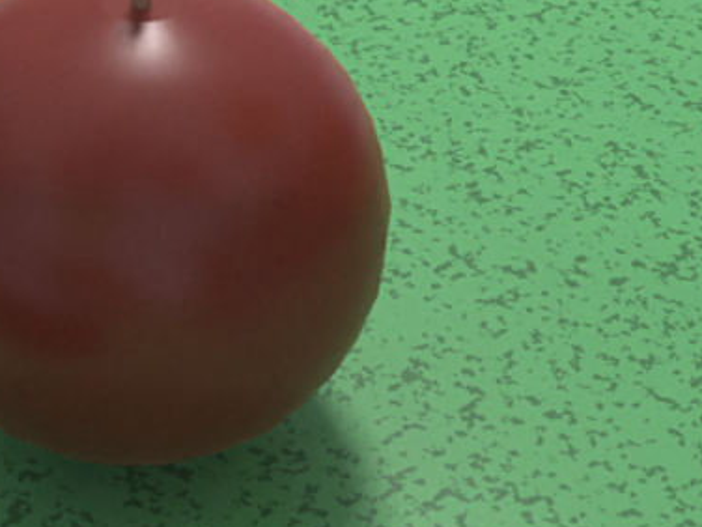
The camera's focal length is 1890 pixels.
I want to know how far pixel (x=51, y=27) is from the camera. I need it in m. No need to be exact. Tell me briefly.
Close to 0.23 m.

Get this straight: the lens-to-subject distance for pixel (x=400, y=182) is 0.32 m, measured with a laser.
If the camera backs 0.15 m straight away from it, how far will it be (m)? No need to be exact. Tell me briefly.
It works out to 0.47 m.

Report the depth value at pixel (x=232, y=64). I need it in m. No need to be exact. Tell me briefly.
0.23 m from the camera.

